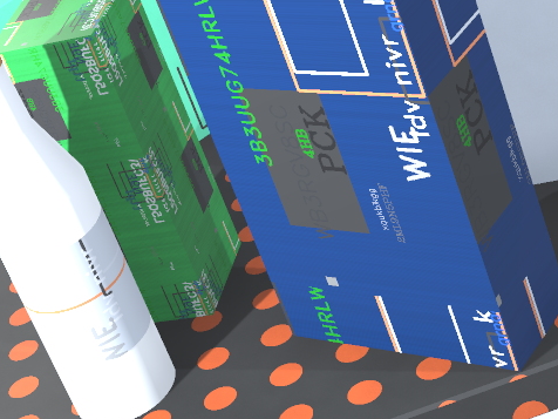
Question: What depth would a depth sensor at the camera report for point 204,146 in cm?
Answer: 120.3

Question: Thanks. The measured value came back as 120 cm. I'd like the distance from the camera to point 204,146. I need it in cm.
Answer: 120

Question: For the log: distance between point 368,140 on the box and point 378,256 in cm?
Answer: 7.7

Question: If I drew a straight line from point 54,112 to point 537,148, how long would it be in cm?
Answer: 27.8

